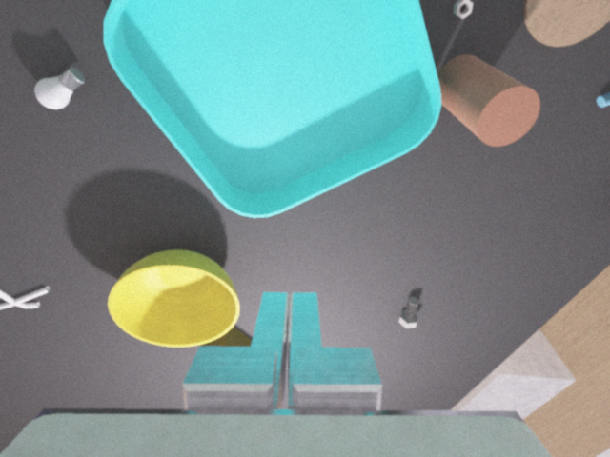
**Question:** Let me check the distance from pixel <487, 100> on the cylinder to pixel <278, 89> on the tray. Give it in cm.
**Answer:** Approximately 17.6 centimeters.

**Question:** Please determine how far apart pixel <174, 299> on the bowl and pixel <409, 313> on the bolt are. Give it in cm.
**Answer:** Around 33.7 centimeters, point to point.

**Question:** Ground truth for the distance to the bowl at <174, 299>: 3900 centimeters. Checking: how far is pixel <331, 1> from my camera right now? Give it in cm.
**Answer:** About 30.3 centimeters.

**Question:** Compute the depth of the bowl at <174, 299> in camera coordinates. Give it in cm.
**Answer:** Roughly 49.1 centimeters. The 3900 centimeters figure must have the wrong number or unit.

